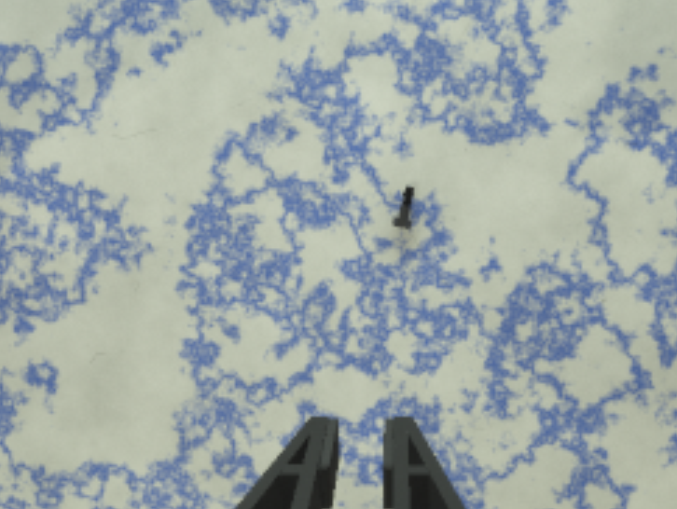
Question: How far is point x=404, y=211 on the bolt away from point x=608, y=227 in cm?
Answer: 11.5

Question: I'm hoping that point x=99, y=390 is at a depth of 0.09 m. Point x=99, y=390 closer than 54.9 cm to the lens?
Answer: yes

